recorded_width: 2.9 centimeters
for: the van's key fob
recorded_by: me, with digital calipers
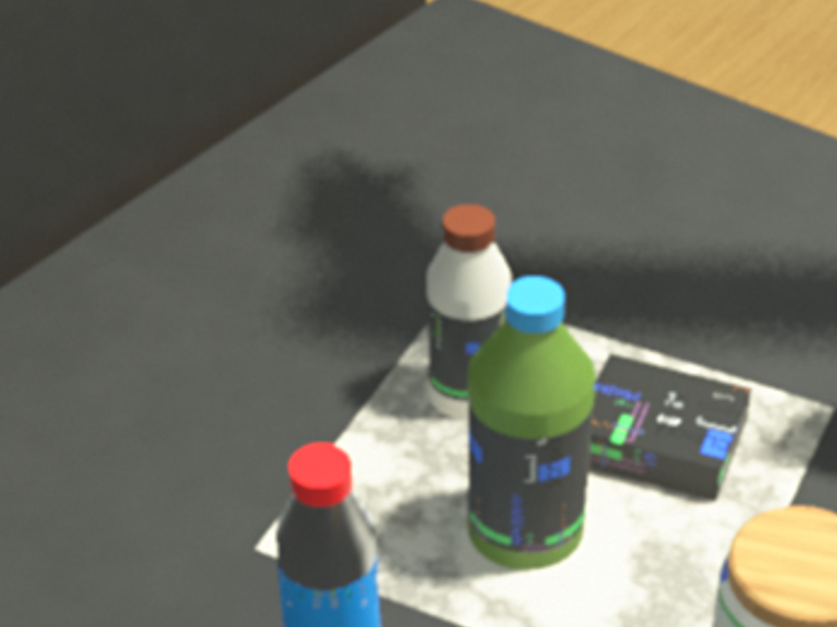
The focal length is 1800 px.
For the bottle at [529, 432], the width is 6.6 centimeters.
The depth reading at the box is 107.3 centimeters.
